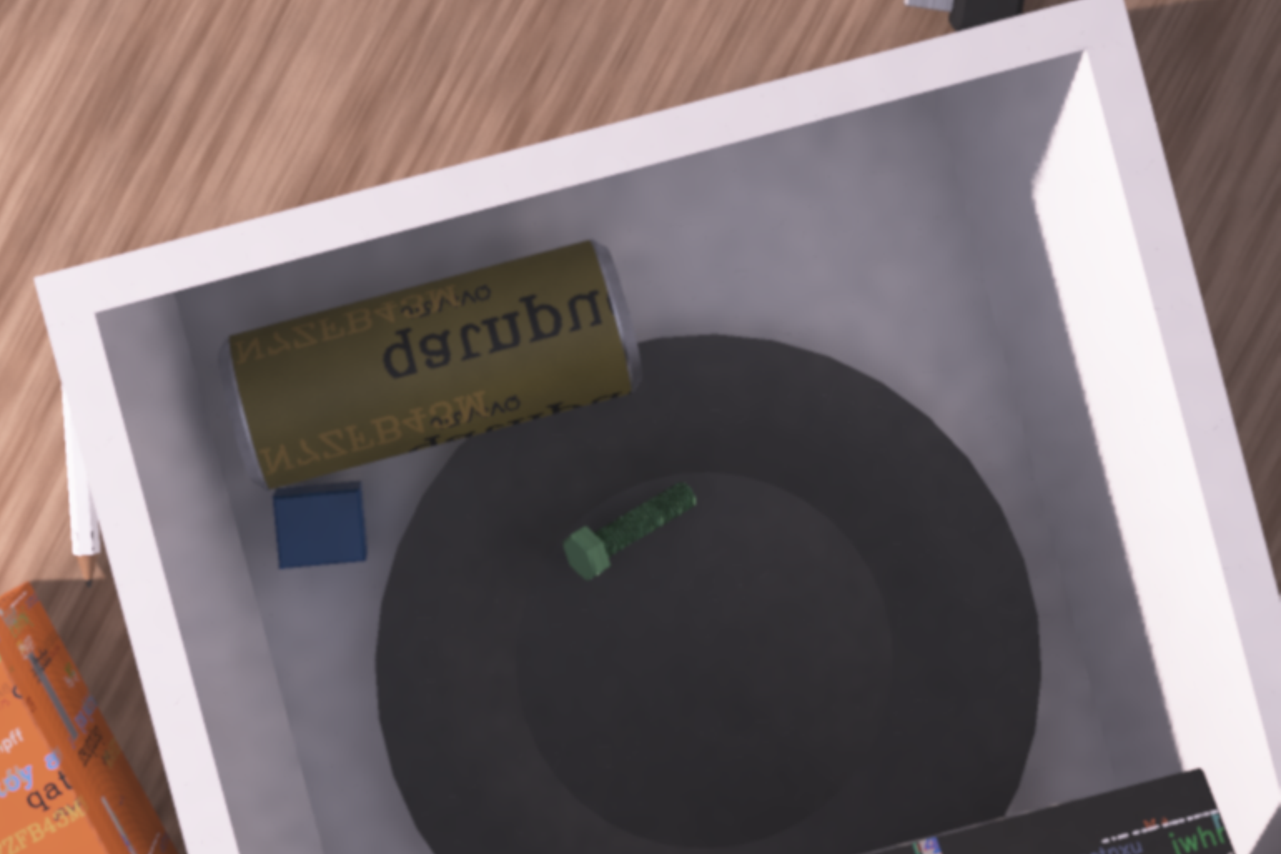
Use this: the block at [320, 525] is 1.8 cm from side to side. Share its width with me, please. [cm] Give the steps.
Physical span ≈ 1.8 cm (as stated)
Answer: 1.8 cm
